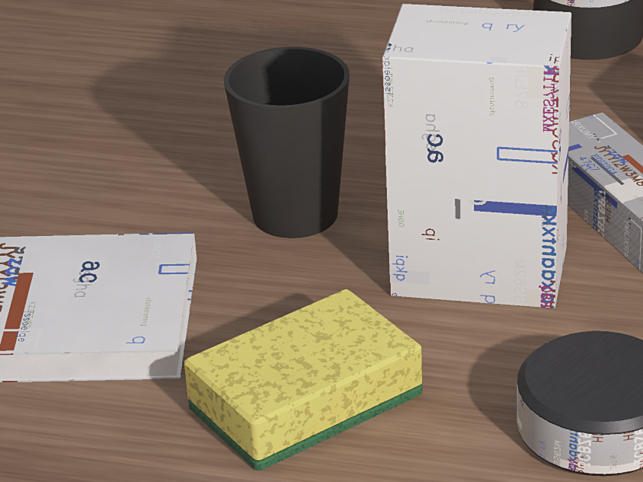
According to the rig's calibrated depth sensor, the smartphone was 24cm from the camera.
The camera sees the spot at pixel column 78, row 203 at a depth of 130.1cm.
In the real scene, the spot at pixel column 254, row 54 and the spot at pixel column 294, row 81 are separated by 3.1cm, point to point.
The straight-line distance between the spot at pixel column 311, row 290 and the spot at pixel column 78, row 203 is 17.9cm.
